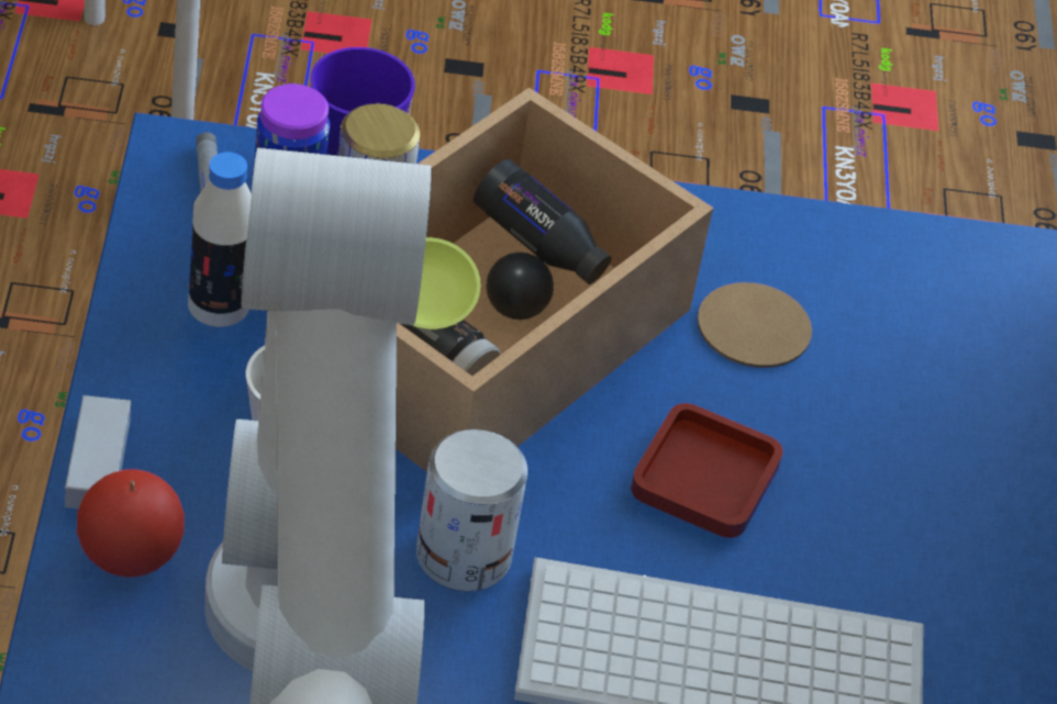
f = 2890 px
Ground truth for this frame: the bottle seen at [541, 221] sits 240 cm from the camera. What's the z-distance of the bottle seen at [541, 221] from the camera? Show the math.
Distance = 240.0 cm (your figure)
No estimate is needed, so the answer is 240.0 cm.
